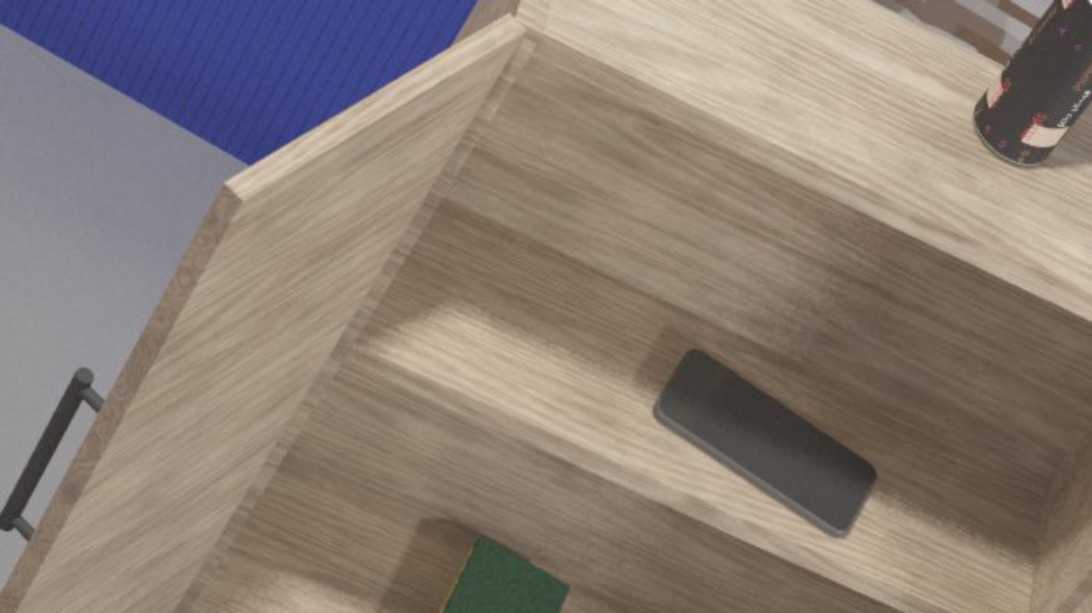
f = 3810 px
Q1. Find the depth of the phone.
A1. 8 feet

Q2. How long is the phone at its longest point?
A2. 0.5 feet

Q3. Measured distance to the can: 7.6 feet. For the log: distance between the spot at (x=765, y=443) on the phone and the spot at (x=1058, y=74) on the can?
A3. 1.3 feet

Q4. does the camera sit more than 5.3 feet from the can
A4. yes

